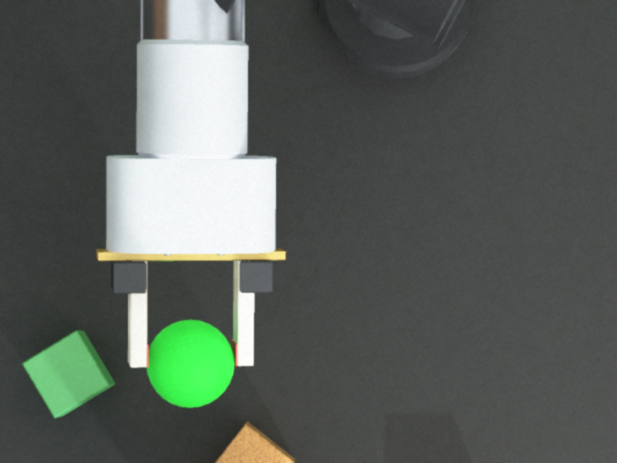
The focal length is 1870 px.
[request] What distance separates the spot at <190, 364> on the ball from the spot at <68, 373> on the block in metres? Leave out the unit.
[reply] 0.143
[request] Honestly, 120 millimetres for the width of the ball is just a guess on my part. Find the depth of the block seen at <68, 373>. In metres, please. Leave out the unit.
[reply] 1.3
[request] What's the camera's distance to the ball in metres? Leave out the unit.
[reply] 1.19
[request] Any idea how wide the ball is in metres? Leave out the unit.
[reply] 0.056
